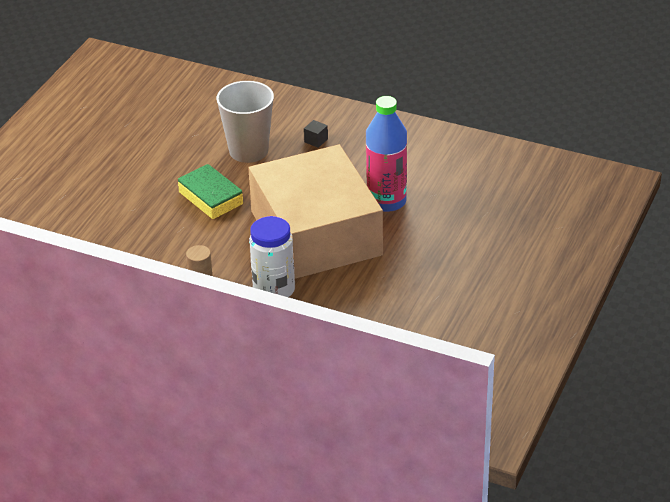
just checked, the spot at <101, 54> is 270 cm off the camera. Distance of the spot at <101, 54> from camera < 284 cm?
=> yes
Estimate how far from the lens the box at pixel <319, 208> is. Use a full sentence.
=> The camera sees the box at pixel <319, 208> at a depth of 227 cm.
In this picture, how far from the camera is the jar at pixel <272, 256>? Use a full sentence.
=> The camera is separated from the jar at pixel <272, 256> by 220 cm.
